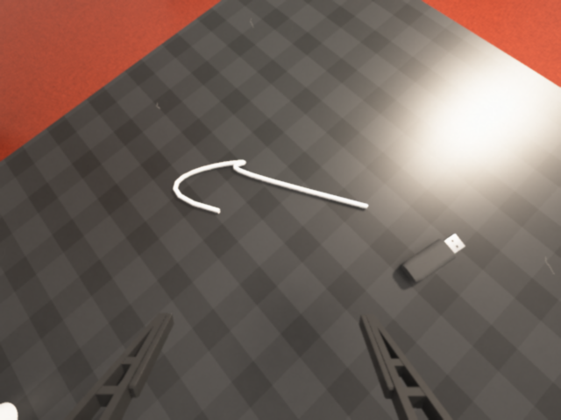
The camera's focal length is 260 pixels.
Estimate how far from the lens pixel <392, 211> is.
223 mm

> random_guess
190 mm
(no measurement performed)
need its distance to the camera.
223 mm

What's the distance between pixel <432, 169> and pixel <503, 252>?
87 mm

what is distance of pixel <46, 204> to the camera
248 mm

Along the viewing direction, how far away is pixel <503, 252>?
208 mm

